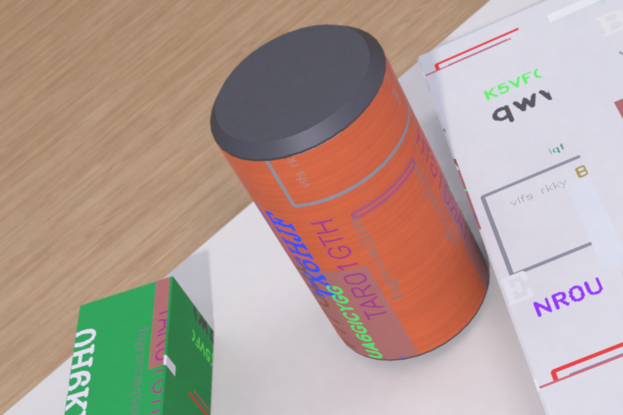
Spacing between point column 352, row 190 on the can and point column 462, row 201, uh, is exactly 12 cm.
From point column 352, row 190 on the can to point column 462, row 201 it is 12 cm.
